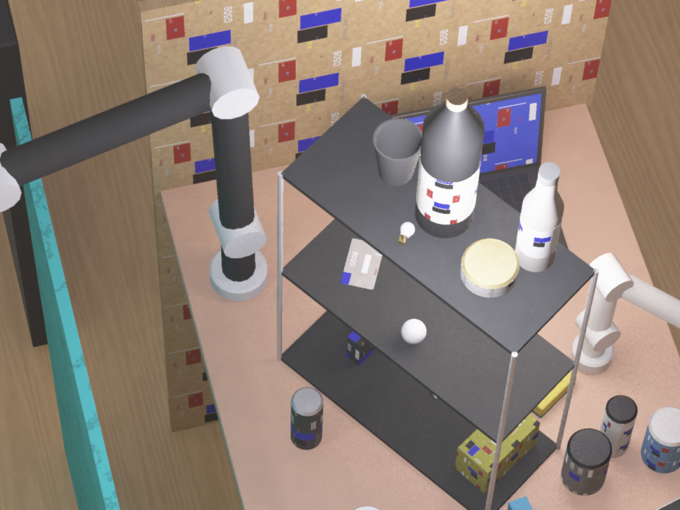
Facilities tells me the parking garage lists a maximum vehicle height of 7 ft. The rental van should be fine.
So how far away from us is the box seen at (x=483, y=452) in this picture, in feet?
14
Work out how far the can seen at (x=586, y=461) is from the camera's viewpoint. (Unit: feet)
14
